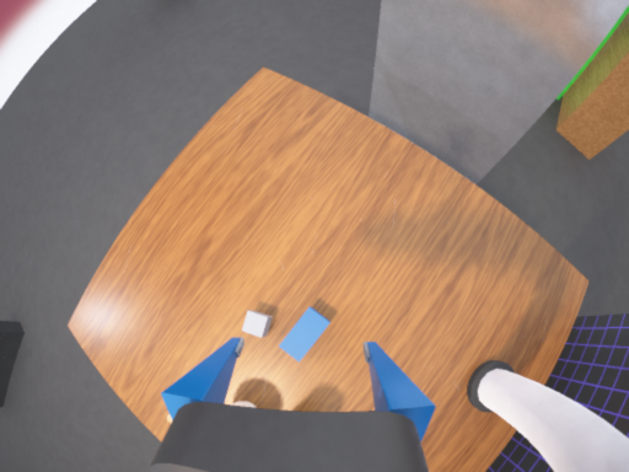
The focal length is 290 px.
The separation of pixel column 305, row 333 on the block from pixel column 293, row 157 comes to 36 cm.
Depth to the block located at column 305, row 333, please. 48.6 cm.
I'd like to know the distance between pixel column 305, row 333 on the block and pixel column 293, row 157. 36 cm.
